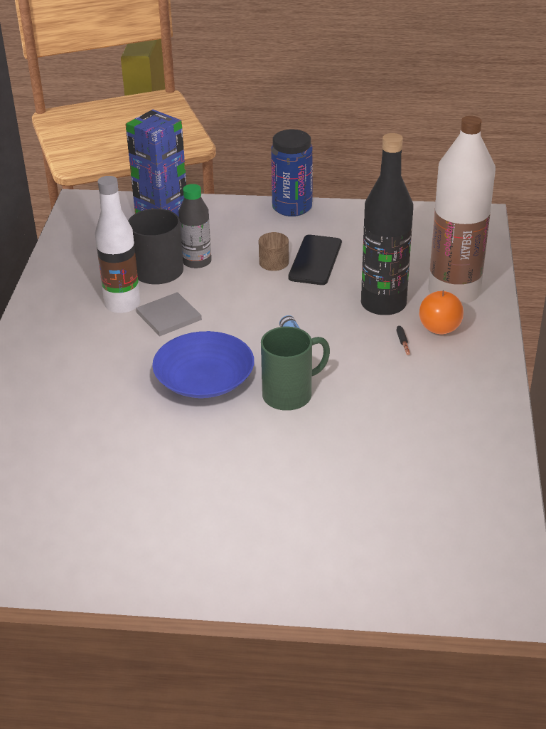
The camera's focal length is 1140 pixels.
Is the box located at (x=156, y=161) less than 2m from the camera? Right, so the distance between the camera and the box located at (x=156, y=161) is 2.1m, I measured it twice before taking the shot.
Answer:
No
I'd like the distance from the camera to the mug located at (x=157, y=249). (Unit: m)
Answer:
2m
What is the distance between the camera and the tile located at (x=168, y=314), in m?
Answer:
2m
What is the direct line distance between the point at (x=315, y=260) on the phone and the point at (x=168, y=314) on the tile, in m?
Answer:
0.3m
